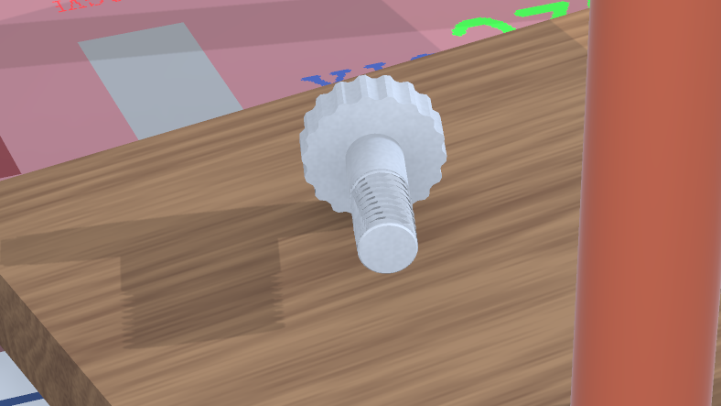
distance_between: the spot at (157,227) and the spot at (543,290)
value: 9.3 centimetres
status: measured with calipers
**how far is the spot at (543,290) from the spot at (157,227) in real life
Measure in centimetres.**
9.3 centimetres

